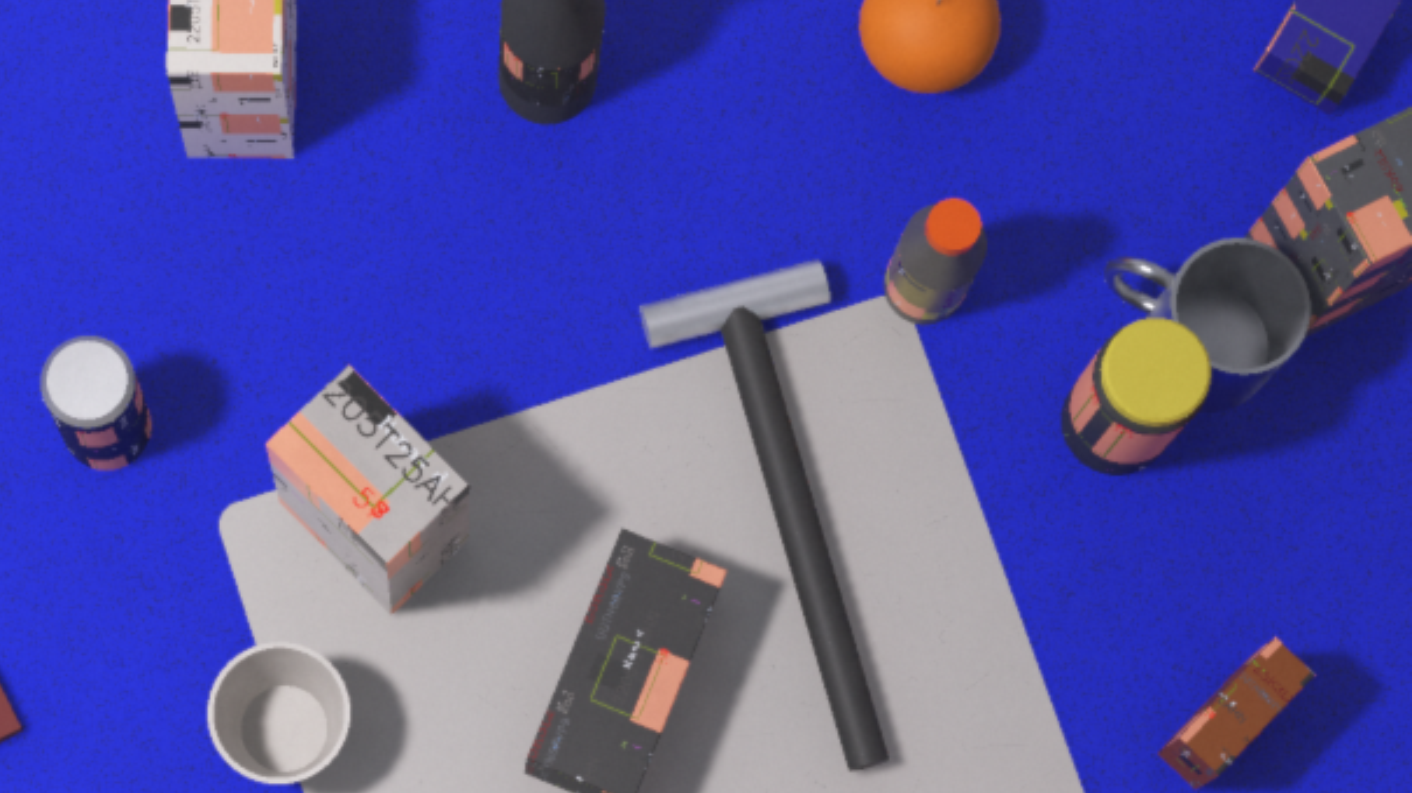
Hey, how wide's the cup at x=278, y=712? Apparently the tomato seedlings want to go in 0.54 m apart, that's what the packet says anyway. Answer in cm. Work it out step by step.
Depth ≈ 224.9 cm
Endpoints: (208, 712), (348, 712)
Apparent size = 348 − 208 = 140 px
Focal length ≈ 3930 px
Real size = depth × apparent size ÷ focal length = 224.9 × 140 ÷ 3930 = 8.0 cm
